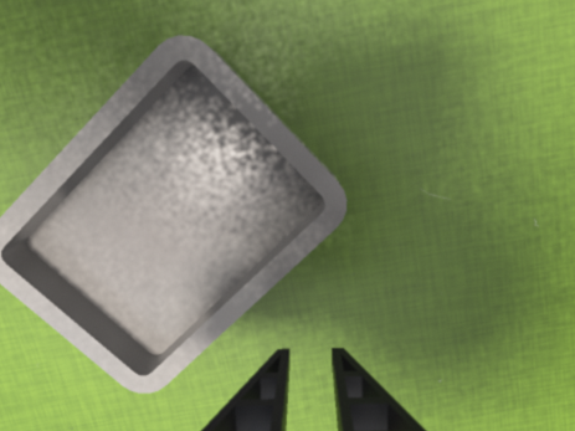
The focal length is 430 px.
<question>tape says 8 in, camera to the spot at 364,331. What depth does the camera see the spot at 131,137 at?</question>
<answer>The spot at 131,137 has a depth from the camera of 7 in.</answer>
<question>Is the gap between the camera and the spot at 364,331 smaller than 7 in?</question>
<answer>No</answer>
